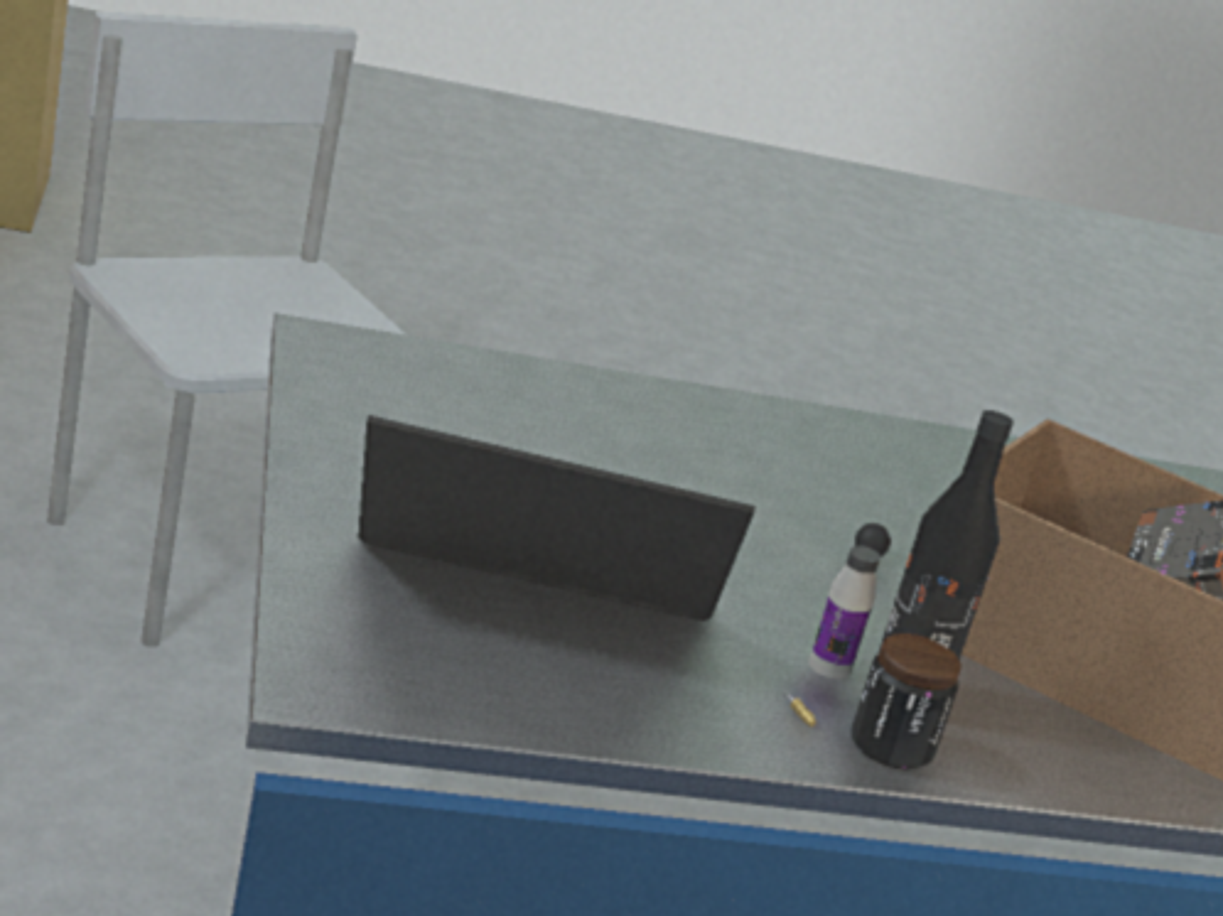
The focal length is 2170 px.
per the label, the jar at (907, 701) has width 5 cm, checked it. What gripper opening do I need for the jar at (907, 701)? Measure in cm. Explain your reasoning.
Physical size = 5.0 cm (your figure)
There's nothing to calculate: the width is 5.0 cm.
